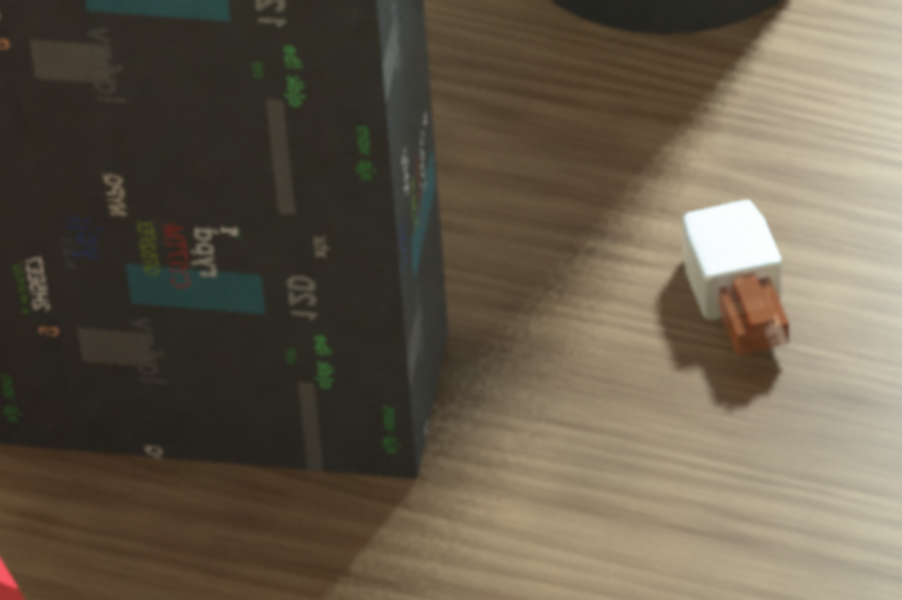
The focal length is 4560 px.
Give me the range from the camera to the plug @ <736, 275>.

around 98.6 cm

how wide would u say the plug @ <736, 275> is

around 1.9 cm

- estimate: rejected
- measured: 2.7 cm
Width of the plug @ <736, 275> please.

2.7 cm

